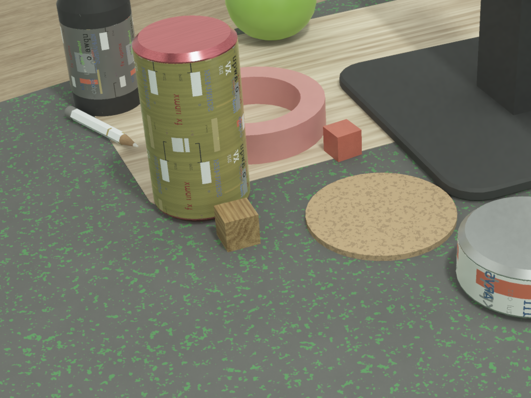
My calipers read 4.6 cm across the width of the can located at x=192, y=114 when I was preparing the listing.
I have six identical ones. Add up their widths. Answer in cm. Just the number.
27.6

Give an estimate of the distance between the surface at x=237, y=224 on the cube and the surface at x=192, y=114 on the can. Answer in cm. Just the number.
5.3

